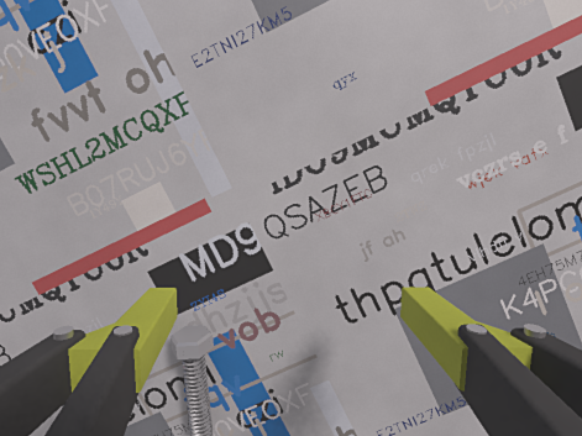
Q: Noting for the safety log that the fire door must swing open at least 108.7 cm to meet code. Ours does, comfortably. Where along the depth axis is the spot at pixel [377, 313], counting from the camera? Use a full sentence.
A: The depth at the spot at pixel [377, 313] is 19.6 cm.
